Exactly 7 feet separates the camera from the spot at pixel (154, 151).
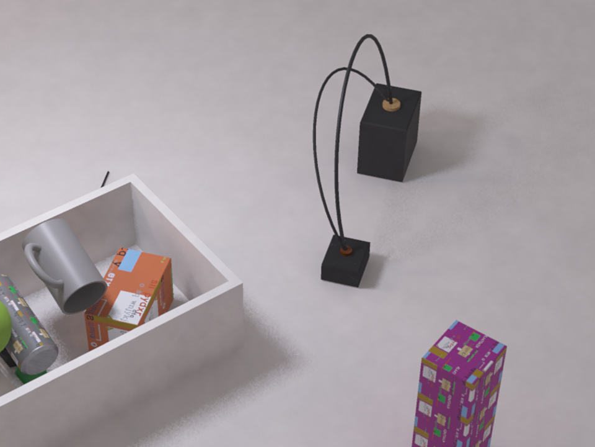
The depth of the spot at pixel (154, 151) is 7 feet.
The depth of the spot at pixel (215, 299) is 6 feet.
